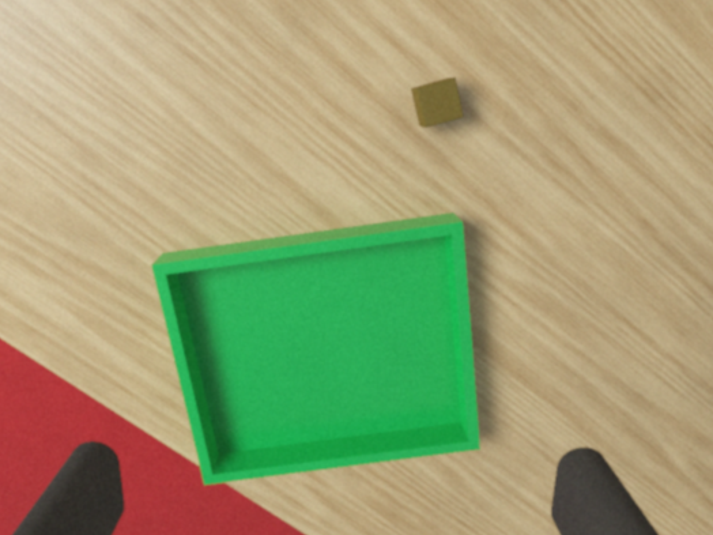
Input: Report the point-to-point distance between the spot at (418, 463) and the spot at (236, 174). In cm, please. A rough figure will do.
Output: 25 cm
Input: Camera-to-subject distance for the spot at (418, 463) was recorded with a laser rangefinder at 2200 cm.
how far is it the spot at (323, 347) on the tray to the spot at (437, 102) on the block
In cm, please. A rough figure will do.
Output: 18 cm
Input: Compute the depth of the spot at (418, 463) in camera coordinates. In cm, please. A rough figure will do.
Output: Roughly 44 cm. The 2200 cm figure must have the wrong number or unit.
